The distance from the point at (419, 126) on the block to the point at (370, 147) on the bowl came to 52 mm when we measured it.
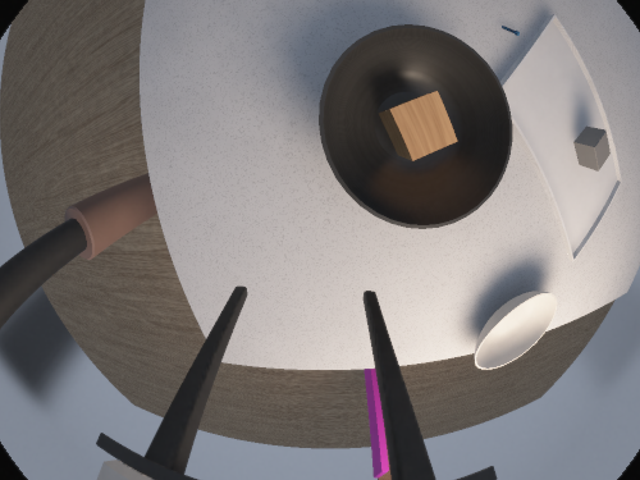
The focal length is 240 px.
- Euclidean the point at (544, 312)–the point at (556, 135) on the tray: 271 mm
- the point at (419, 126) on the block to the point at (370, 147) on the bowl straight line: 52 mm
